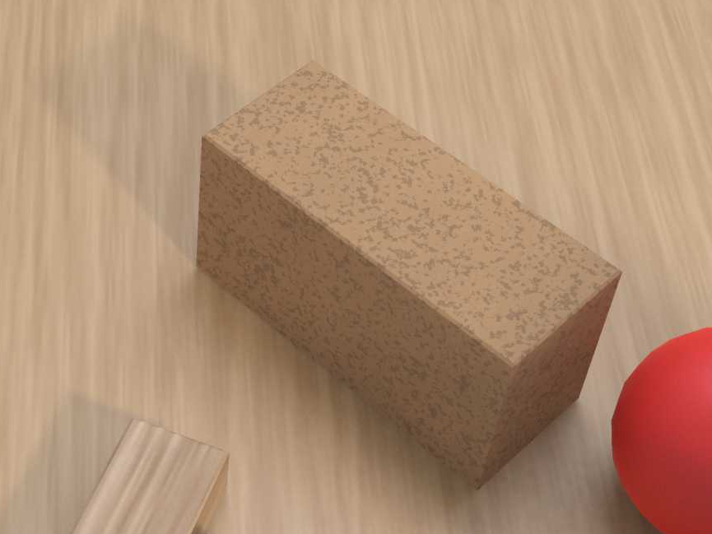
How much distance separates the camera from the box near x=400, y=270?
17.6 inches.
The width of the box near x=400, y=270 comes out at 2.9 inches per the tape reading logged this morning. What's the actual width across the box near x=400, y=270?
2.9 inches.
